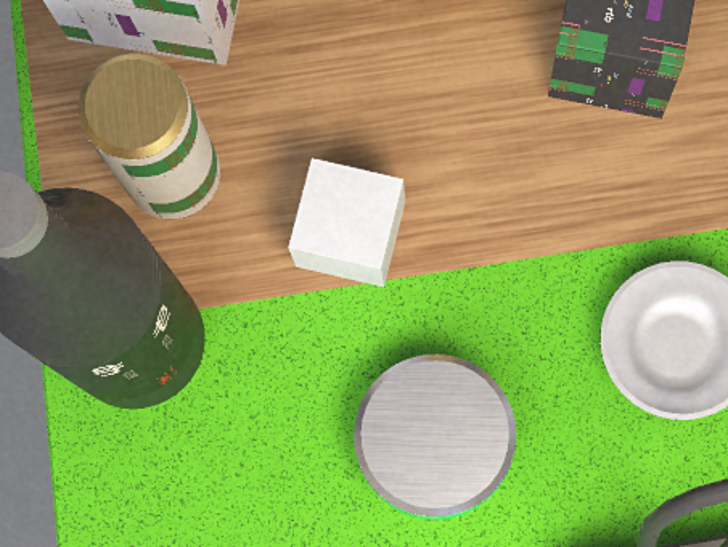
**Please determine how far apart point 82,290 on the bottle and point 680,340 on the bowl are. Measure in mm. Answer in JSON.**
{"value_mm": 355}

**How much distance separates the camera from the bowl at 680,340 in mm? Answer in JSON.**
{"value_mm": 959}

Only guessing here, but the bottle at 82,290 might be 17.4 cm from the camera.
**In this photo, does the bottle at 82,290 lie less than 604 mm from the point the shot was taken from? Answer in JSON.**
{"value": false}

